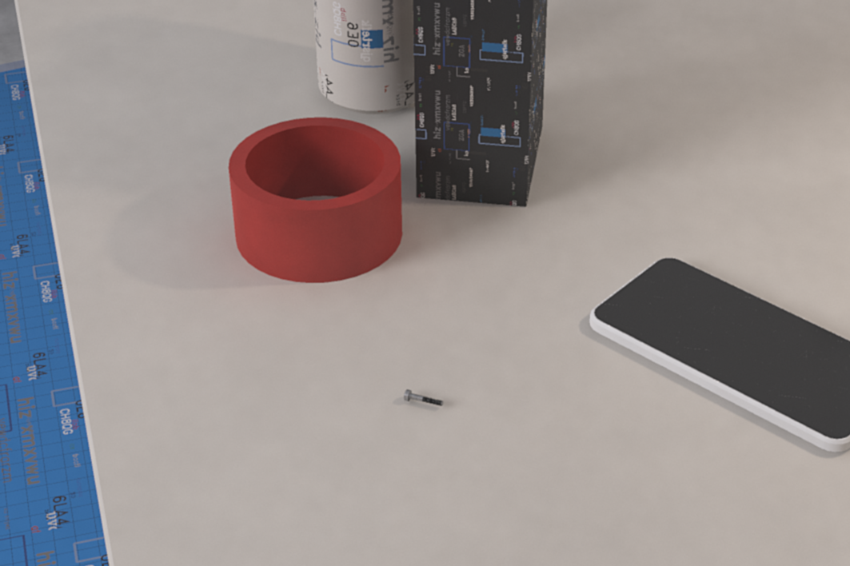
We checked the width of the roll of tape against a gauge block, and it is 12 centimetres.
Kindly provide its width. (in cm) 12 centimeters.
